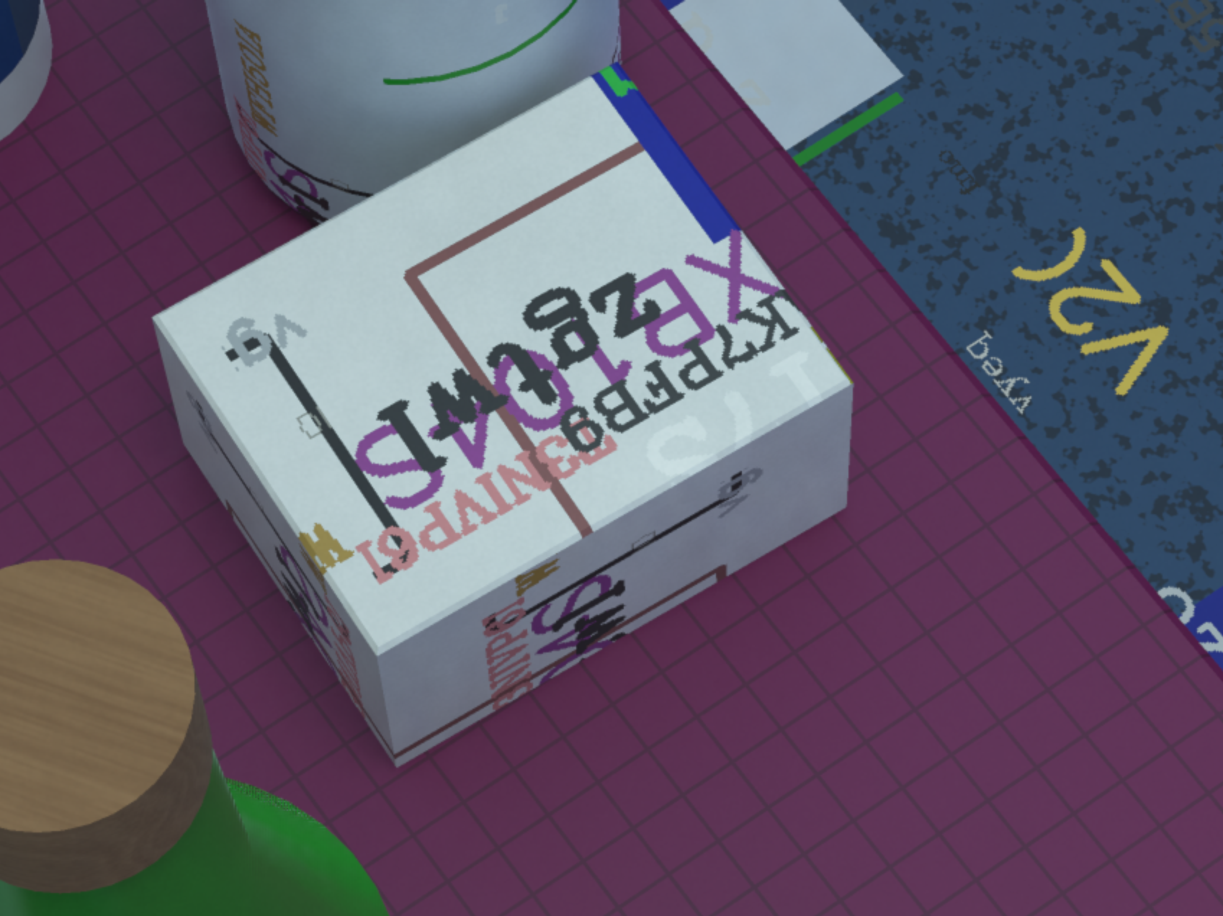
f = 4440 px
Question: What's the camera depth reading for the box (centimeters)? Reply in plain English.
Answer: Depth: 66.9 cm.

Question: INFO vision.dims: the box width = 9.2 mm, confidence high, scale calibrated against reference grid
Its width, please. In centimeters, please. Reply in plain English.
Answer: That 9.2 mm doesn't fit this picture. I'd estimate 9.2 cm.

